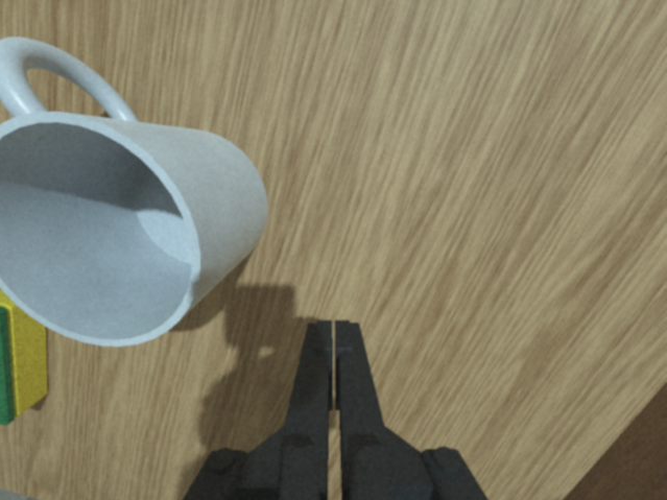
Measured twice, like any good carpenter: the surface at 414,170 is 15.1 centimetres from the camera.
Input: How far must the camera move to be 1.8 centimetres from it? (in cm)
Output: That comes to 13.3 centimetres.
